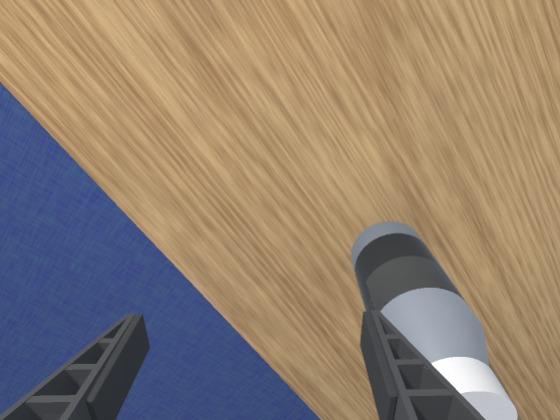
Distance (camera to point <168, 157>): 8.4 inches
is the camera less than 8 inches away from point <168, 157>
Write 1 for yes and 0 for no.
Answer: 0
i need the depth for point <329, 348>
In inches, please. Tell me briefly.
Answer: The depth is 10.6 inches.
